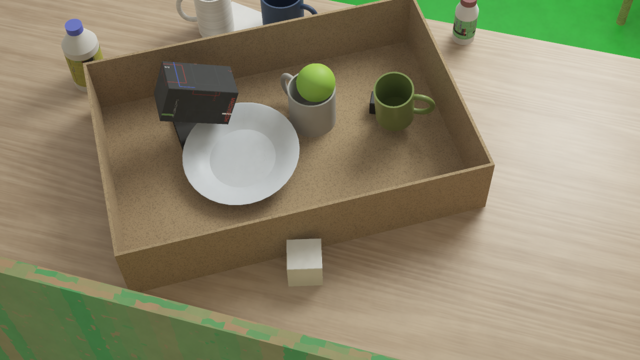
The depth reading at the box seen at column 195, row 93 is 1.5 metres.
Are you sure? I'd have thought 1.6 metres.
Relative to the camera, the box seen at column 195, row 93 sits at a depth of 1.5 metres.
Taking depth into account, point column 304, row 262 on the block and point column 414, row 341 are 0.2 metres apart.
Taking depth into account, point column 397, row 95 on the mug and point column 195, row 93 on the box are 0.4 metres apart.
